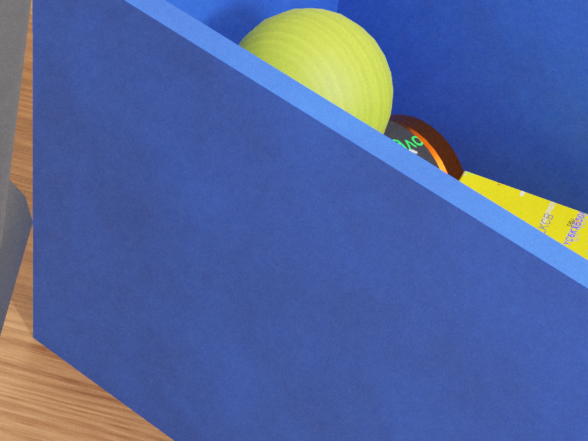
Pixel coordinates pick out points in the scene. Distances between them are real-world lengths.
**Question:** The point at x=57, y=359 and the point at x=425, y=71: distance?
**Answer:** 21.3 centimeters

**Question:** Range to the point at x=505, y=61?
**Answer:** 93.8 centimeters

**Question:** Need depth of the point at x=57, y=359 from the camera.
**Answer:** 94.1 centimeters

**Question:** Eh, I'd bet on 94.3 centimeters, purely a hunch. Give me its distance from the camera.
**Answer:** 94.1 centimeters

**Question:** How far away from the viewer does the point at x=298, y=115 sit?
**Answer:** 74.4 centimeters

